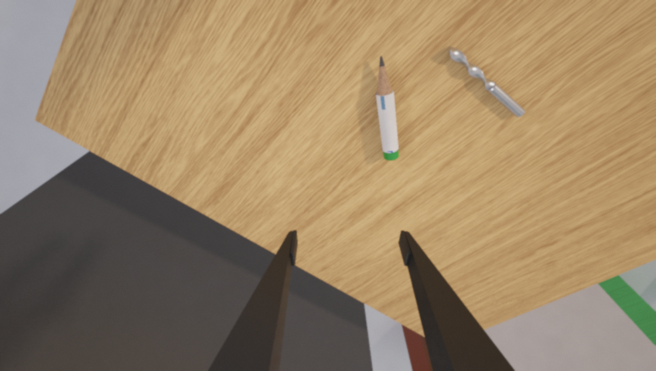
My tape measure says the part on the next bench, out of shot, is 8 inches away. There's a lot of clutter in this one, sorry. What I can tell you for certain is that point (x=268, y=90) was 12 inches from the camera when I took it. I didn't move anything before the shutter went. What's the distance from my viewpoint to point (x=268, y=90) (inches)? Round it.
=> 12 inches
